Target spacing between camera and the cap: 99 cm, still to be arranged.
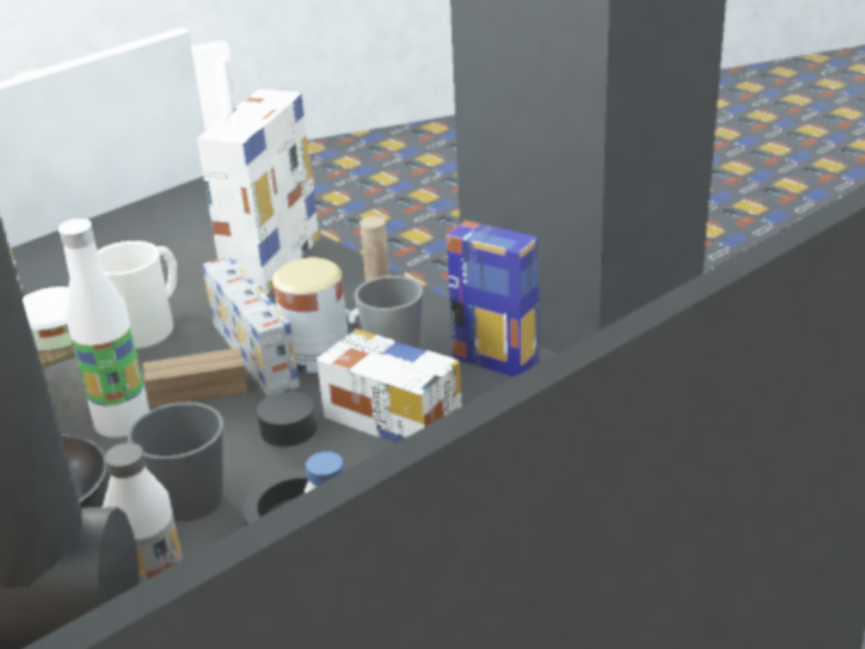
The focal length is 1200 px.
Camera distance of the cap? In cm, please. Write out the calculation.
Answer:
True size: about 5.7 cm
Endpoints: (259, 419), (315, 419)
Apparent size = 315 - 259 = 56 px
Distance from the camera = focal length * true size / apparent size = 1200 * 5.7 / 56 = 122.1 cm
